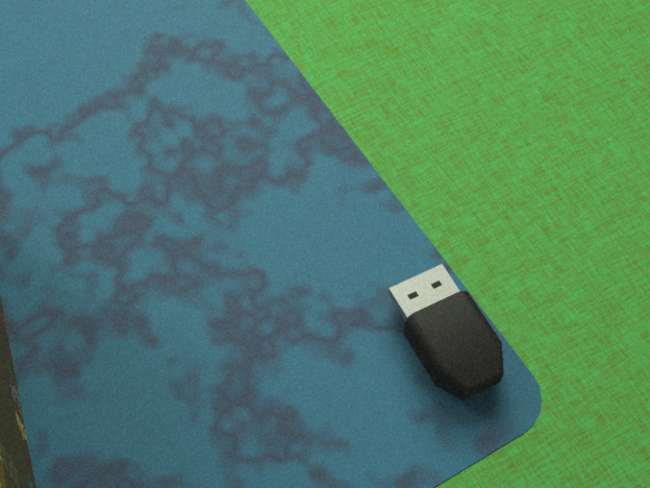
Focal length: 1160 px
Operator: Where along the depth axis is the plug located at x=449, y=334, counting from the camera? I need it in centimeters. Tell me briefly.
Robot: 25.5 cm or so.
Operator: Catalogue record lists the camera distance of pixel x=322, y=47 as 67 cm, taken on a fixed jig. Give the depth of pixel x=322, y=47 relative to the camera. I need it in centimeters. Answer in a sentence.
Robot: The stated value is 67 cm.
